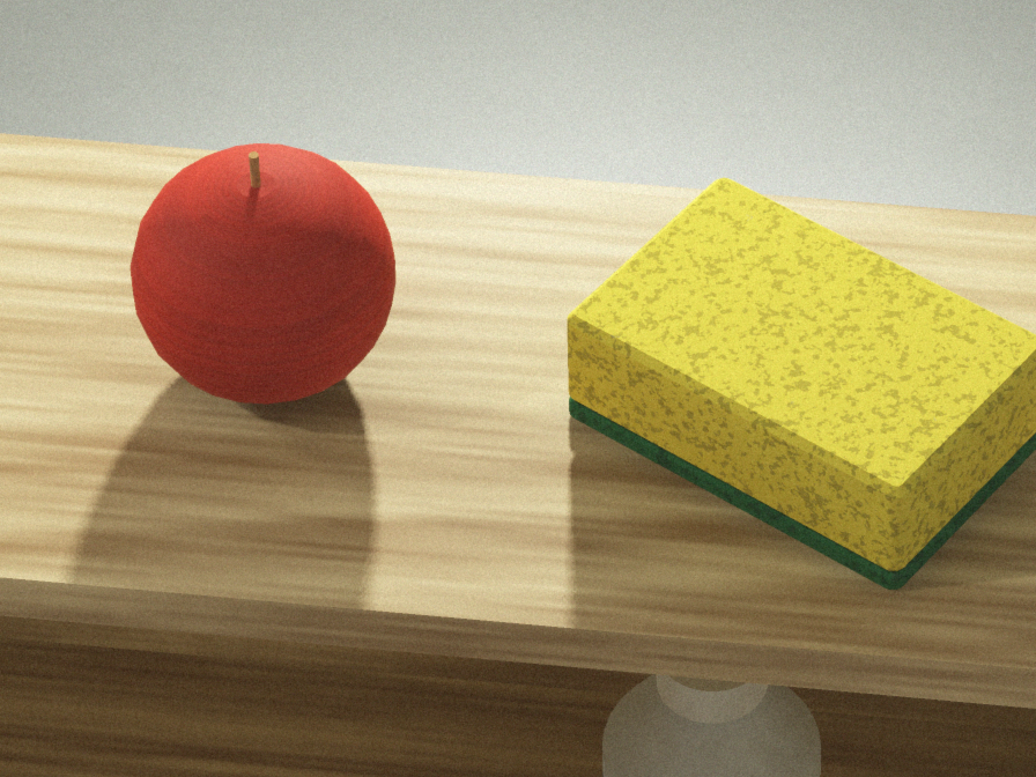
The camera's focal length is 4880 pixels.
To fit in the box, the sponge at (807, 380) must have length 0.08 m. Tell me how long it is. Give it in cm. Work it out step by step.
Depth ≈ 124.2 cm
Opposite edges: (614, 272), (1002, 484)
Span in the image = sqrt((1002 - 614)^2 + (484 - 272)^2) = 442 px
Actual span = depth * span in the image / focal length = 124.2 * 442 / 4880 = 11.2 cm
